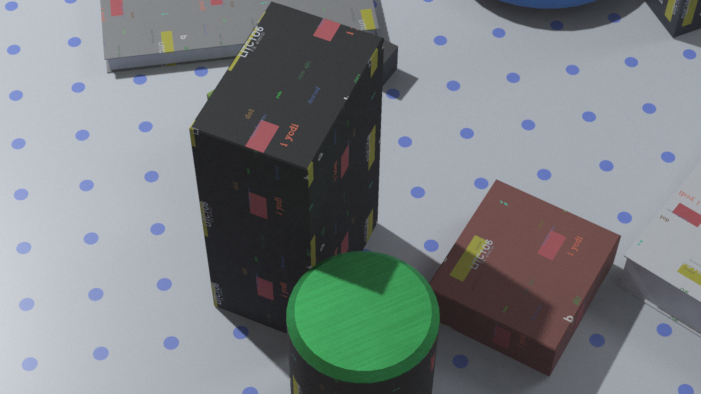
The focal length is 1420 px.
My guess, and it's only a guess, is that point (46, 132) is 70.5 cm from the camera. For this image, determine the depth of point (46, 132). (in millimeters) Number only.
885

